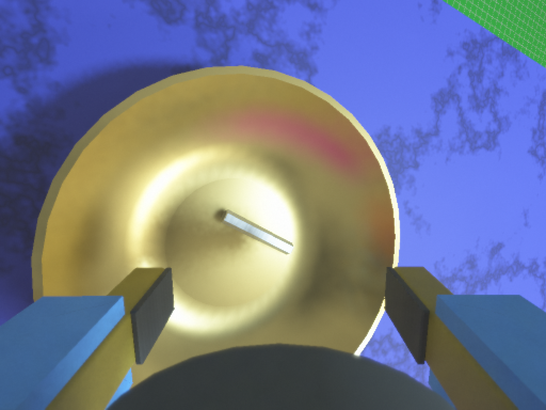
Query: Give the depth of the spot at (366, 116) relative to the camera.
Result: 20.4cm
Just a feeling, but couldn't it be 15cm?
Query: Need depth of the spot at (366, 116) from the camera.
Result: 20.4cm
